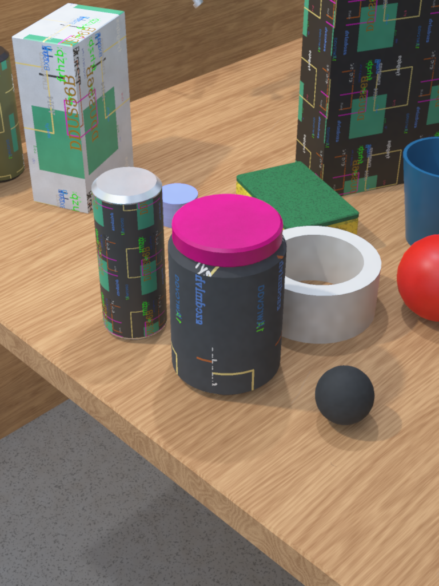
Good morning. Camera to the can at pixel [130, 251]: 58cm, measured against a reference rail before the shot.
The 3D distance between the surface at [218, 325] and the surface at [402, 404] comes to 13.2cm.
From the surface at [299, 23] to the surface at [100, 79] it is 79.9cm.
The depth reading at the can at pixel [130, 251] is 58cm.
